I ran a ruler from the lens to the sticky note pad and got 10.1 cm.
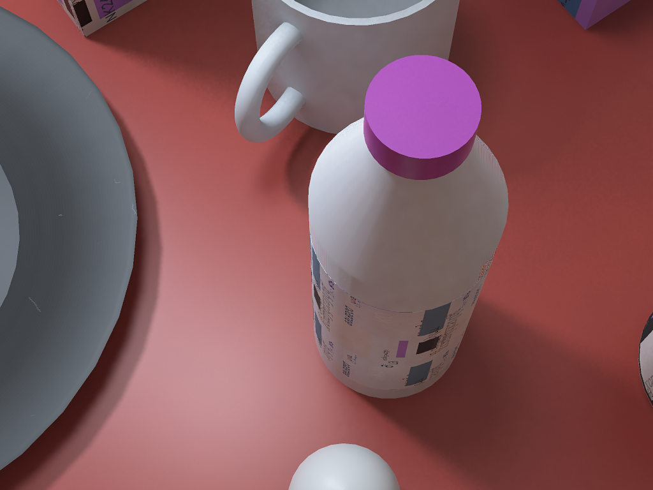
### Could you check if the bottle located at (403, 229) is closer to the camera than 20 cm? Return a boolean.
false

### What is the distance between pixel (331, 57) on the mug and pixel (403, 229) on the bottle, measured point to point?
About 14.5 cm apart.

